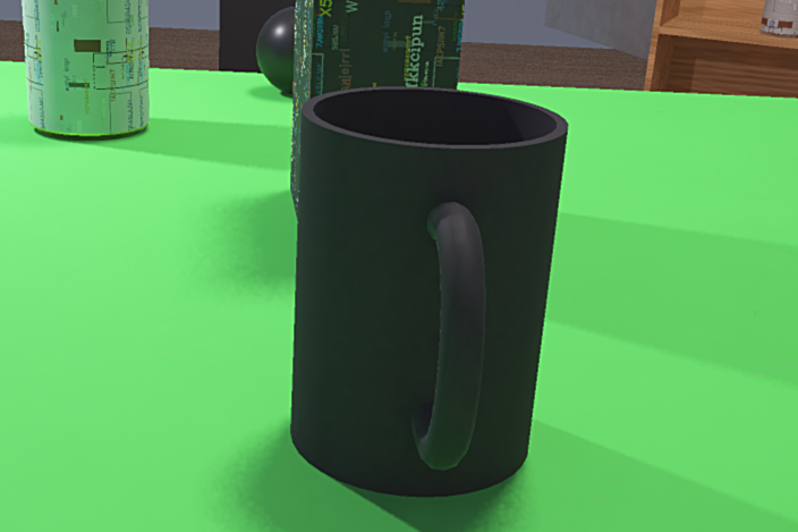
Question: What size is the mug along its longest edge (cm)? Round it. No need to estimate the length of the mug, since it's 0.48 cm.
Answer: That 0.48 cm doesn't fit this picture. I'd estimate 11 cm.

